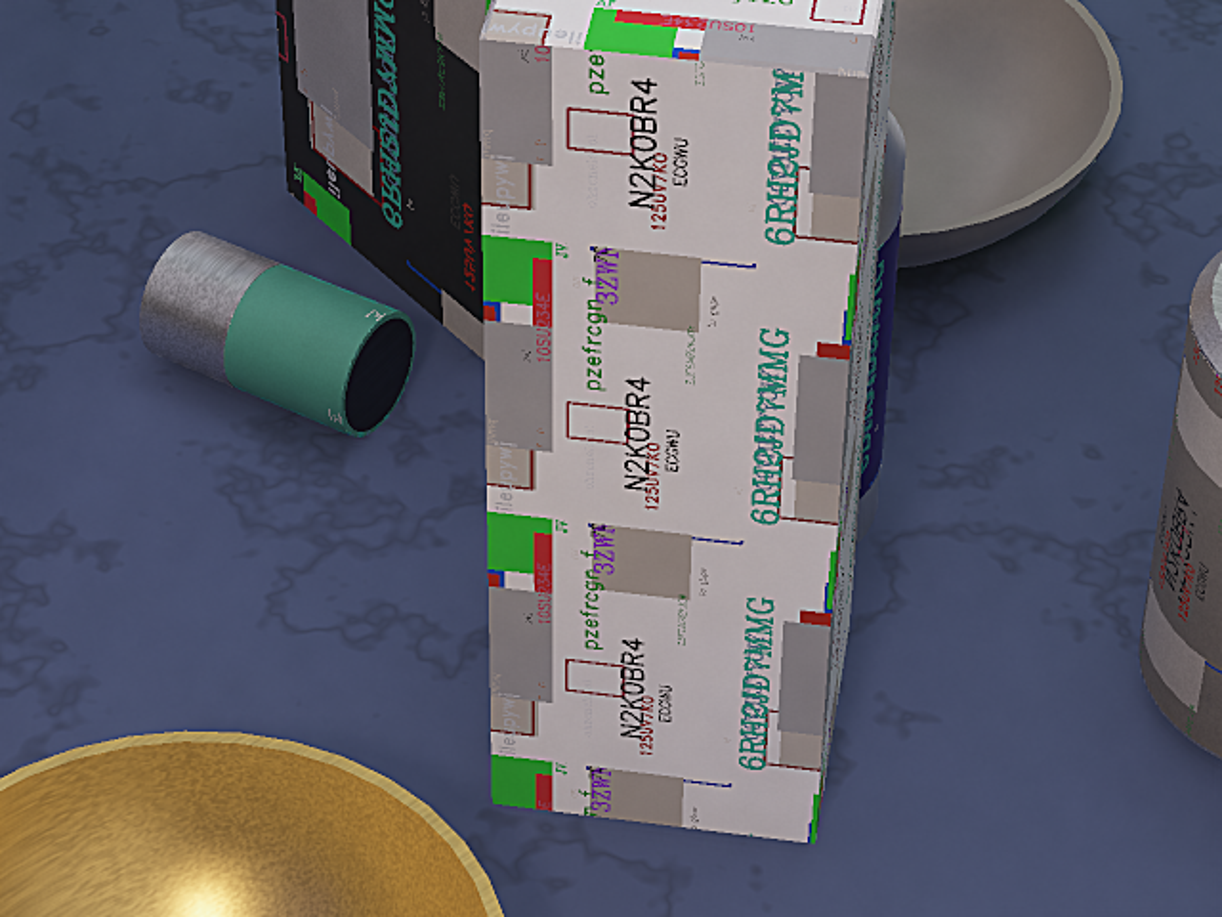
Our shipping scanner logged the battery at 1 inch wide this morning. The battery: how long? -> 2.1 inches
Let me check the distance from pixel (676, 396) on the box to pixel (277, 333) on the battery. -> 5.9 inches
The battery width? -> 1 inch
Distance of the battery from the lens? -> 27 inches
